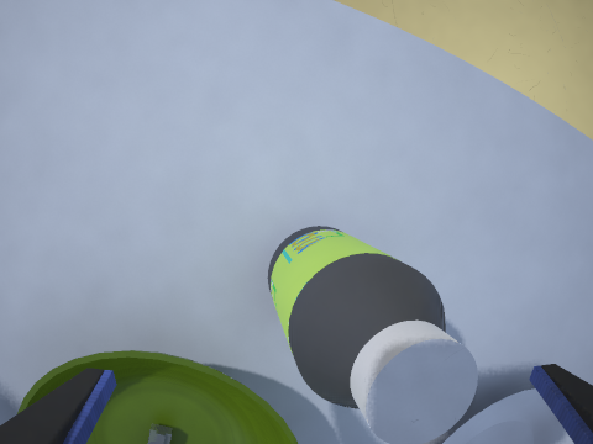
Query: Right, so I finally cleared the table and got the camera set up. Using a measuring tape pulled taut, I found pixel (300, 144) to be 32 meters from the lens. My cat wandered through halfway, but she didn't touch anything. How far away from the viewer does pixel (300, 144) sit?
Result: I think there's been a mix-up: it looks like 0.198 meters, not 32 meters.
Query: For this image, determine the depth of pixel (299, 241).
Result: Approx. 0.181 meters.
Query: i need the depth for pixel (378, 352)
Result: Approx. 0.091 meters.
